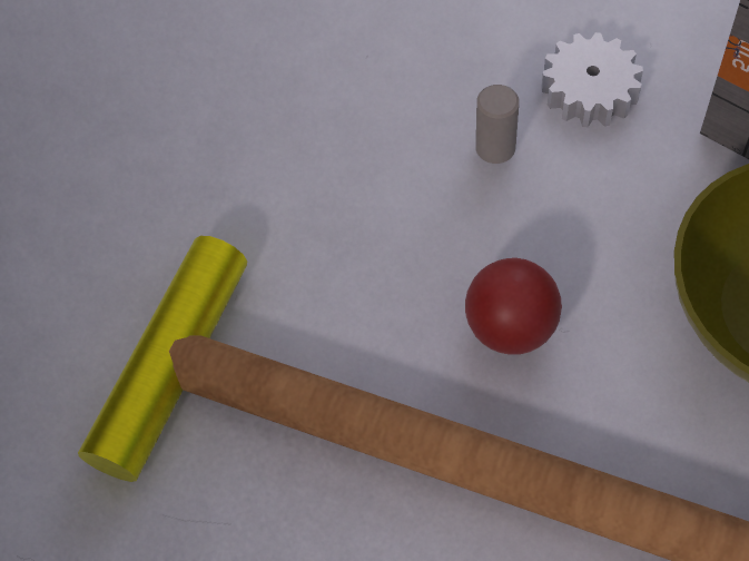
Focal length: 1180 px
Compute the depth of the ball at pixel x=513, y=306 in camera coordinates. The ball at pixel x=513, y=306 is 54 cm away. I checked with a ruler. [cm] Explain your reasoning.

Distance ≈ 54.0 cm (your figure)
No estimate is needed, so the answer is 54.0 cm.
